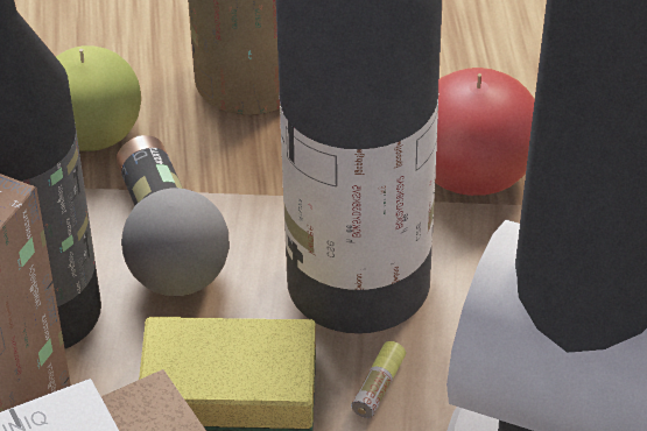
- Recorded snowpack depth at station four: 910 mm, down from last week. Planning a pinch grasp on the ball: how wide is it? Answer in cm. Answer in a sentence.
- The physical width of the ball comes out to 6.5cm.
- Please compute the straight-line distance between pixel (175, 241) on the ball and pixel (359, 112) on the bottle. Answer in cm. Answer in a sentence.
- From pixel (175, 241) on the ball to pixel (359, 112) on the bottle it is 16.7cm.
